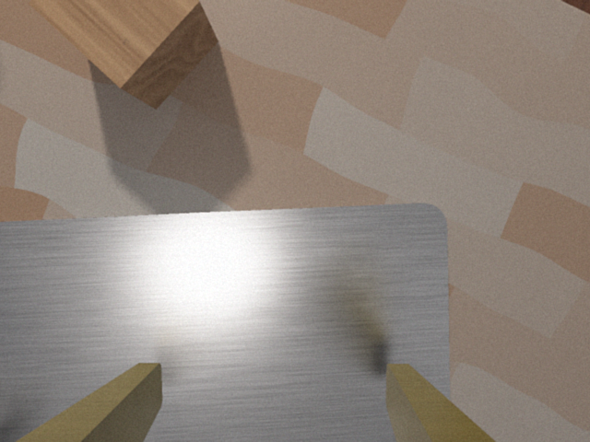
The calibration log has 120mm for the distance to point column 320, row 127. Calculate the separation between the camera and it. 120mm.
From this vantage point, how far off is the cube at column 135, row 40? Around 93mm.
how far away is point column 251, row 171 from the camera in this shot Around 121mm.
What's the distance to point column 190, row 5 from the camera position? Around 92mm.
